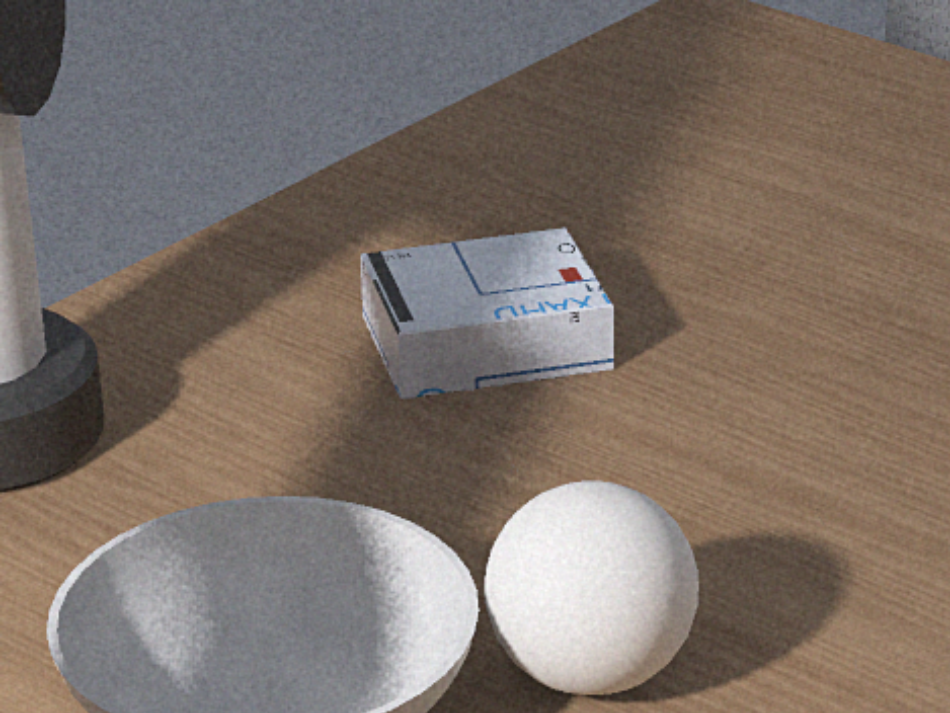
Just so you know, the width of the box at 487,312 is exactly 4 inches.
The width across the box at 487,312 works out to 4 inches.
